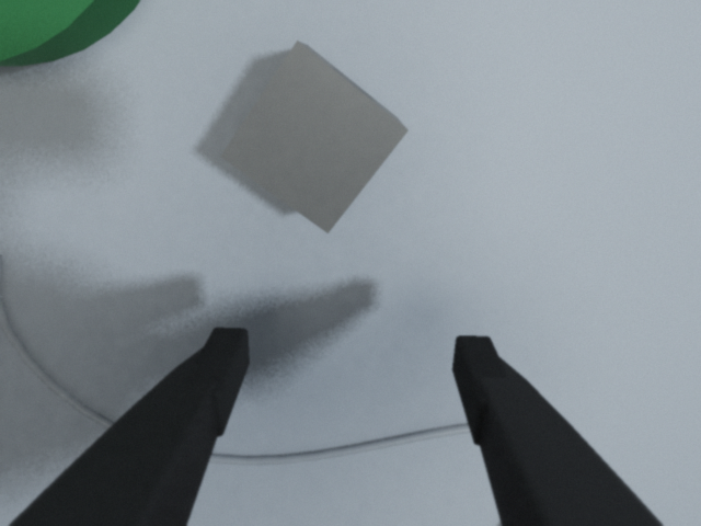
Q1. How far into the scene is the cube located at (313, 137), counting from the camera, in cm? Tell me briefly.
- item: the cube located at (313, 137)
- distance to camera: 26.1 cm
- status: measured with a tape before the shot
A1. It's 26.1 centimeters away.

